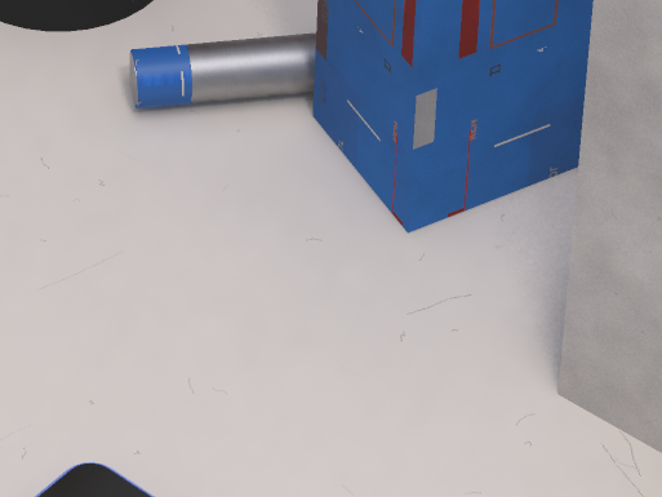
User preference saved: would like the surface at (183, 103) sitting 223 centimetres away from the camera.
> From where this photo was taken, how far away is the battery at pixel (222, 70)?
Approximately 201 centimetres
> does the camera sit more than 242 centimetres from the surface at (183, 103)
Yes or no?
No
